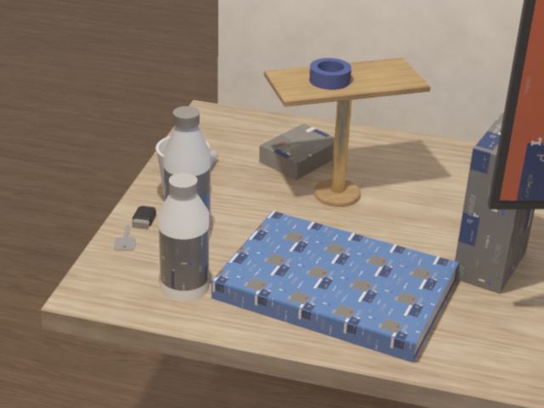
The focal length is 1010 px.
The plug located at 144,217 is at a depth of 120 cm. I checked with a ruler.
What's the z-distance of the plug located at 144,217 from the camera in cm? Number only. 120
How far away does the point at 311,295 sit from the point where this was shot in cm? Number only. 106.1
